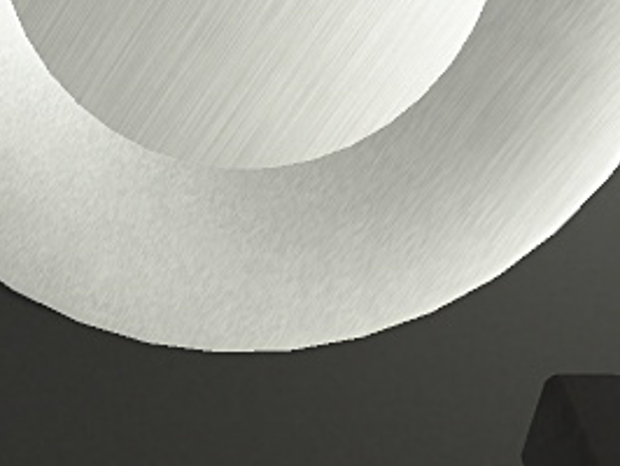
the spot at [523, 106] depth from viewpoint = 26.5 cm
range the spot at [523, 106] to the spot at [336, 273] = 6.6 cm
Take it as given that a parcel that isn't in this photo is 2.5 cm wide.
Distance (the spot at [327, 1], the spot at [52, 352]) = 12.7 cm
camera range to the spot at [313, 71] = 26 cm
